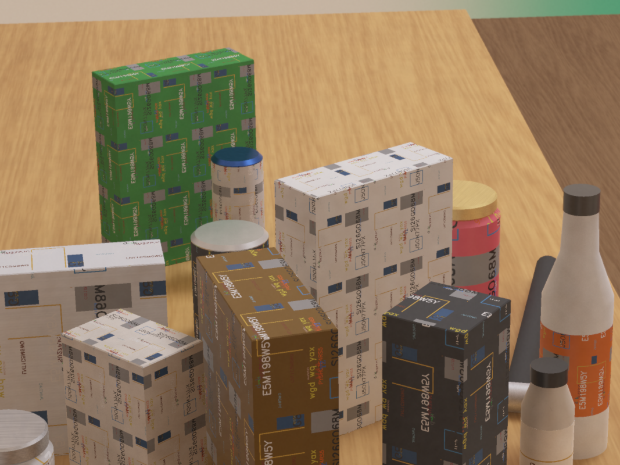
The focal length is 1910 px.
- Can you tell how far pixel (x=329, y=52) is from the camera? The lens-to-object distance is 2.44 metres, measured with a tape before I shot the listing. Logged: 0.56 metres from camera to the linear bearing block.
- I'll go with the given 2.44 metres.
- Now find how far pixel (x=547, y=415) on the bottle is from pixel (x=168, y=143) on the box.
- 0.55 metres
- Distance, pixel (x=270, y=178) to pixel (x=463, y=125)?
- It comes to 0.27 metres.
